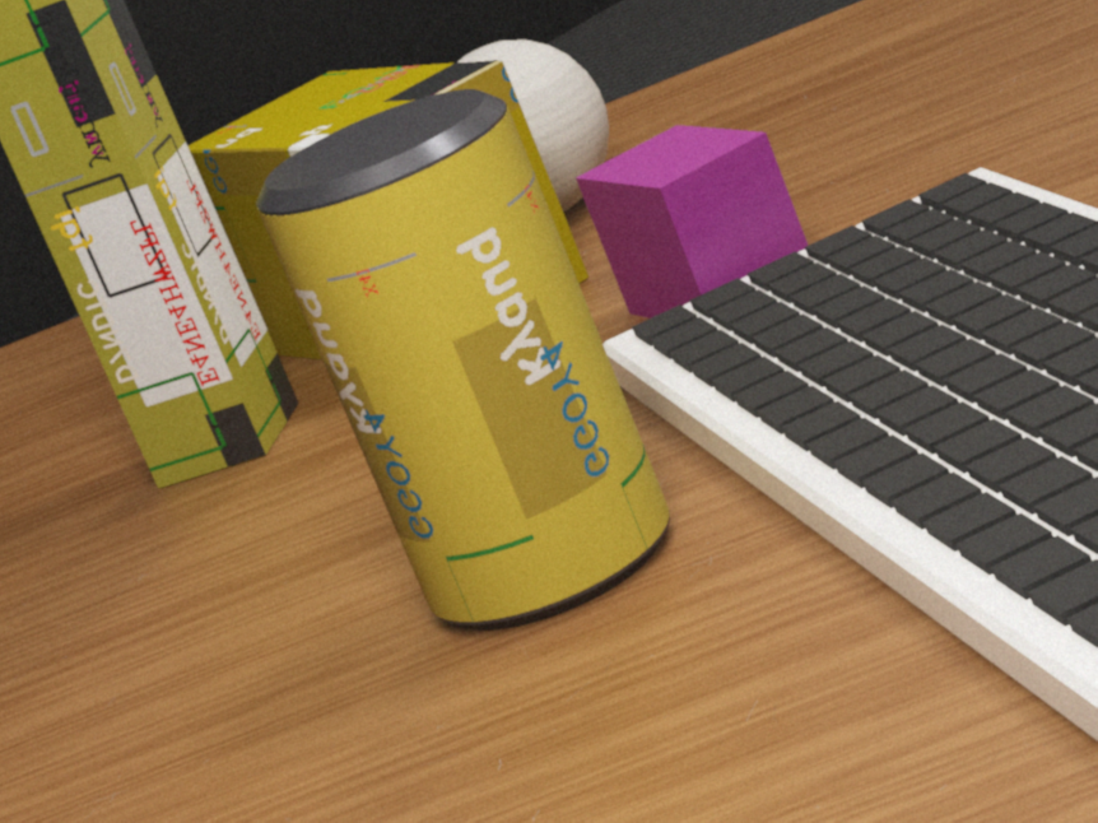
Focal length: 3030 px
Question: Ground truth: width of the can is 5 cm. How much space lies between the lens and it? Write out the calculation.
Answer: Physical size ≈ 5.0 cm (as stated)
Opposite edges: (346, 416), (588, 312)
Size in pixels = √((588 − 346)² + (416 − 312)²) = 263 px
Depth = focal length × physical size / size in pixels = 3030 × 5.0 / 263 = 57.6 cm
